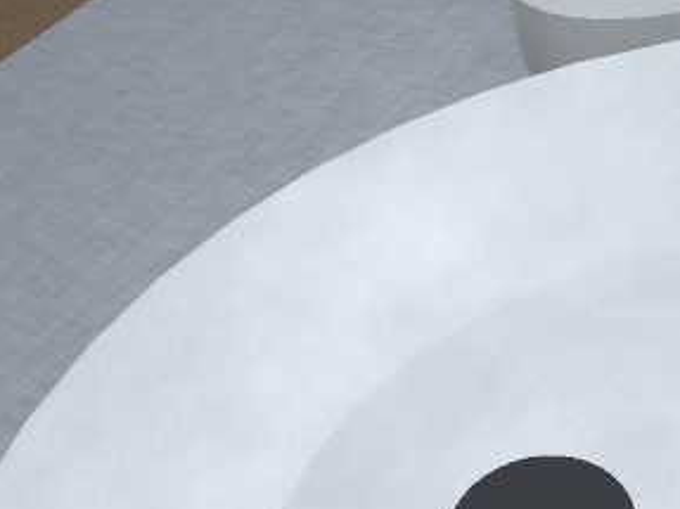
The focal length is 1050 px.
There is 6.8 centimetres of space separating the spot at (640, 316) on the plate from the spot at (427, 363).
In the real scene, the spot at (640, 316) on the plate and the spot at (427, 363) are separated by 6.8 centimetres, point to point.
